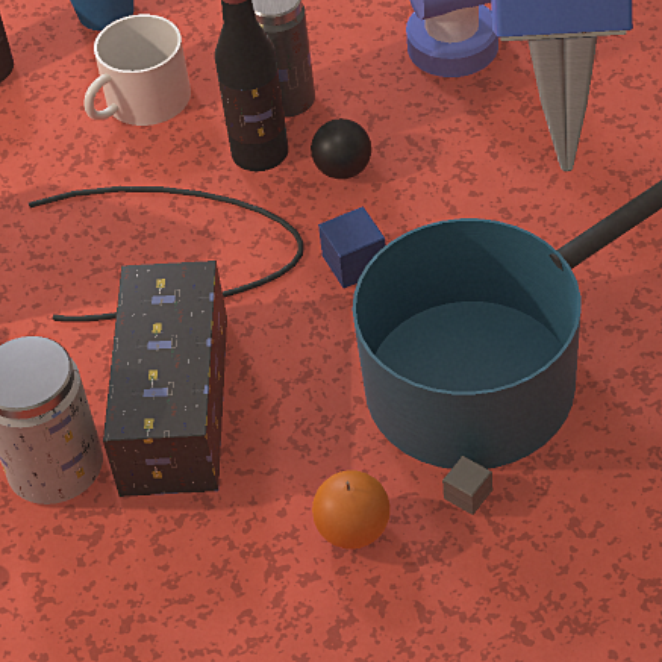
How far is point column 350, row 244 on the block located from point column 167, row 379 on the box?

About 0.24 meters

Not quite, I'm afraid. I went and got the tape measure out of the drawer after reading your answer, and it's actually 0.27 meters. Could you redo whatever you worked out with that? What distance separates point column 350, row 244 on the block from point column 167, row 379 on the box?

0.27 meters

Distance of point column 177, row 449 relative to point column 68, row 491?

About 0.13 meters

